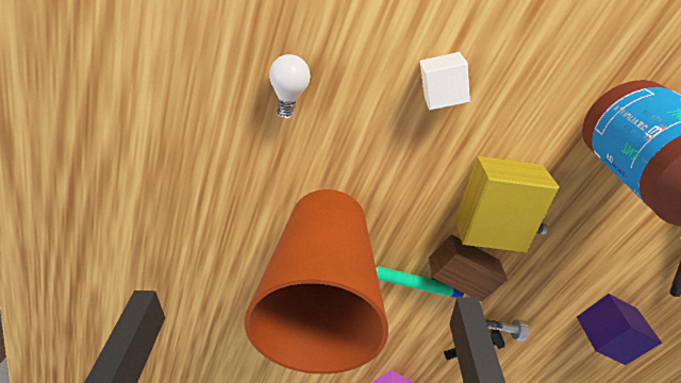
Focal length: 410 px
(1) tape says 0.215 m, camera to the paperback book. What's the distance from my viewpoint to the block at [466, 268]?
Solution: 0.332 m.
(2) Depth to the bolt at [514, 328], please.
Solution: 0.387 m.
